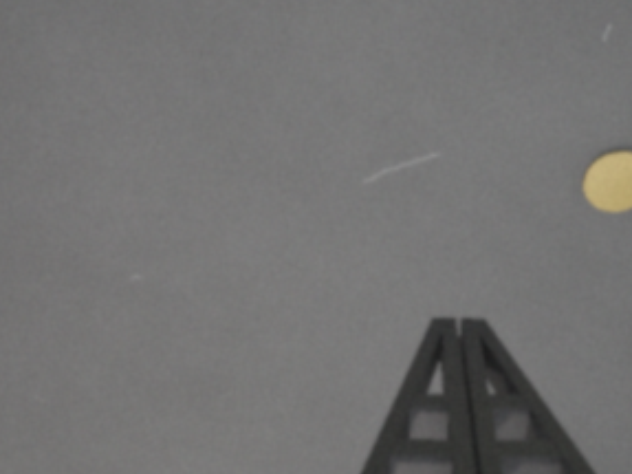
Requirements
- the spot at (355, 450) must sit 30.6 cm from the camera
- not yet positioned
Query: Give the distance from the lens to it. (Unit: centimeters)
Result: 28.2 centimetres.
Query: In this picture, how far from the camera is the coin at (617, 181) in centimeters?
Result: 20 centimetres.
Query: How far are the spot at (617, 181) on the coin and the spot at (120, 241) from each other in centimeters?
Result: 15.8 centimetres.
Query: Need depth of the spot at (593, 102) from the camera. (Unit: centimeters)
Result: 19 centimetres.
